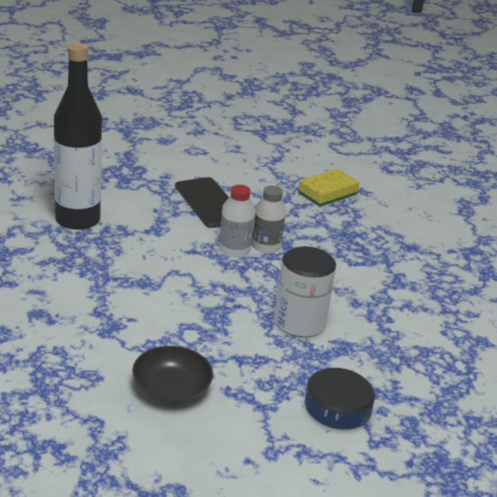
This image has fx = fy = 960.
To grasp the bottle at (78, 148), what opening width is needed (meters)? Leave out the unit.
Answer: 0.07
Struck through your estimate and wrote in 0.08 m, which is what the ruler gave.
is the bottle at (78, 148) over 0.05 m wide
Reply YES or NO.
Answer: YES.
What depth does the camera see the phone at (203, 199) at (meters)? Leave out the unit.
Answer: 1.78
